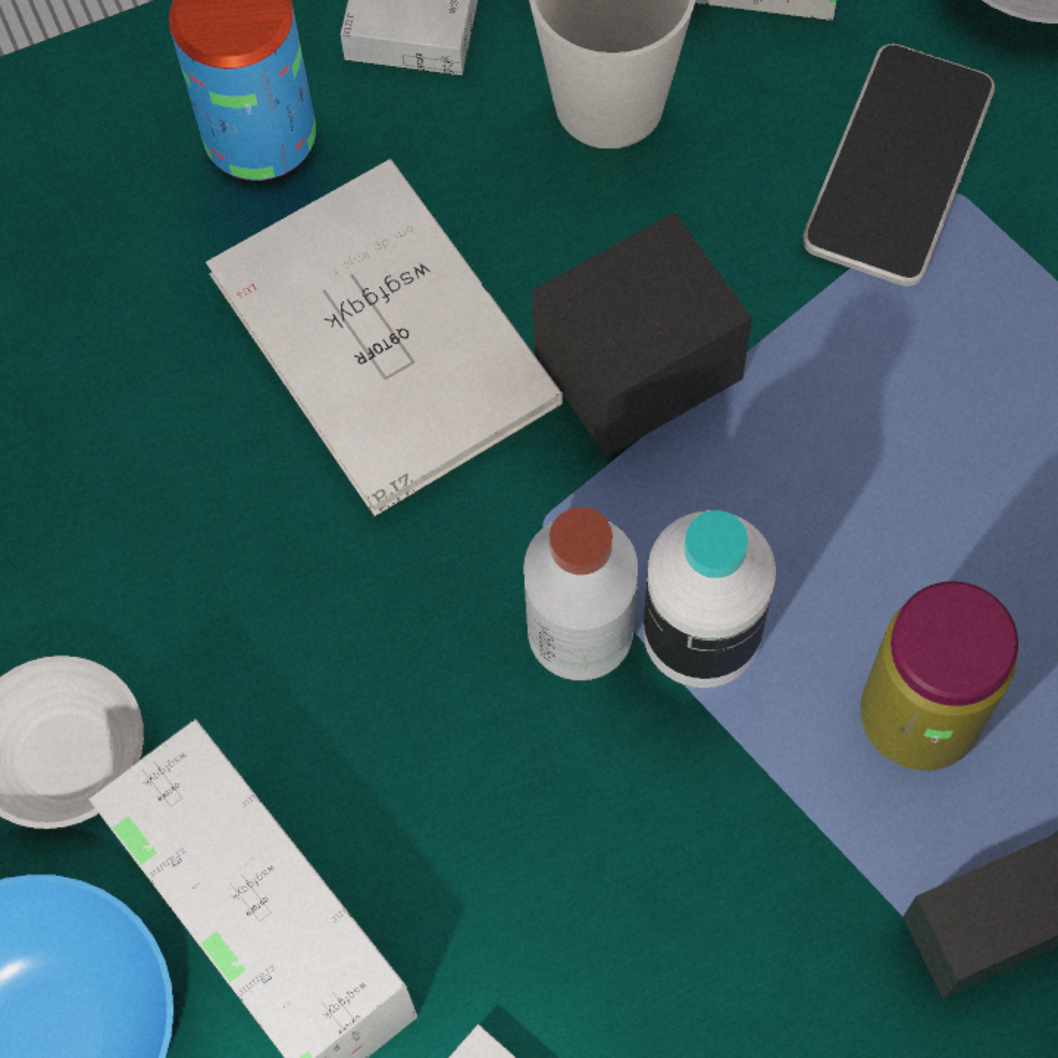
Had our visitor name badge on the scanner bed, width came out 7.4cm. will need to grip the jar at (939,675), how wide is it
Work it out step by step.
Depth: about 106.1 cm
Edge pixels: (881, 646), (997, 704)
Apparent size = sqrt((997 - 881)^2 + (704 - 646)^2) = 130 px
Focal length: about 2210 px
Physical size = depth * apparent size / focal length = 106.1 * 130 / 2210 = 6.2 cm
